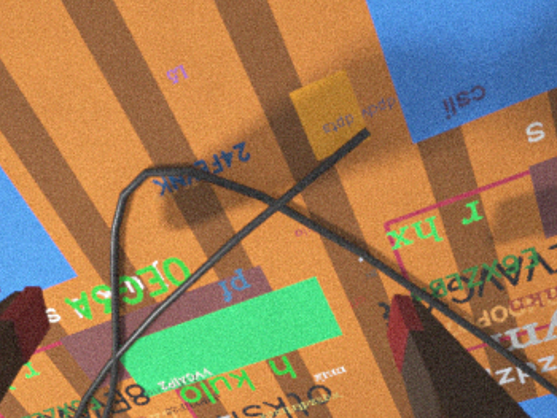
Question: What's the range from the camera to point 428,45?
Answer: 15cm

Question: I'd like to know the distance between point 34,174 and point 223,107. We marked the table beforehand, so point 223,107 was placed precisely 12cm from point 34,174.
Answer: 12cm

